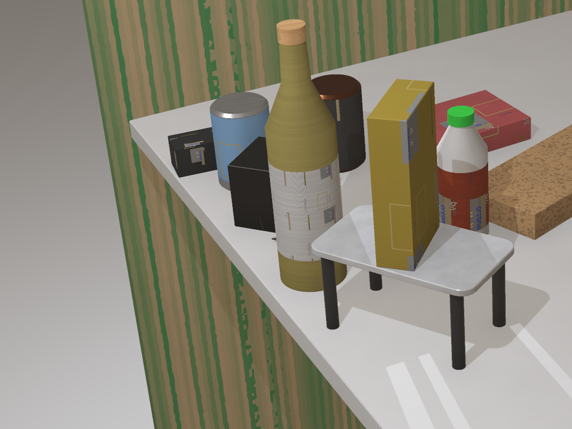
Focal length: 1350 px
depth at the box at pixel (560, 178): 1.6 m.
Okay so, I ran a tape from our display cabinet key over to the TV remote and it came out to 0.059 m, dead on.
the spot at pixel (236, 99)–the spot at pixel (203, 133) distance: 0.1 m.
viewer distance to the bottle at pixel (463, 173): 1.5 m.
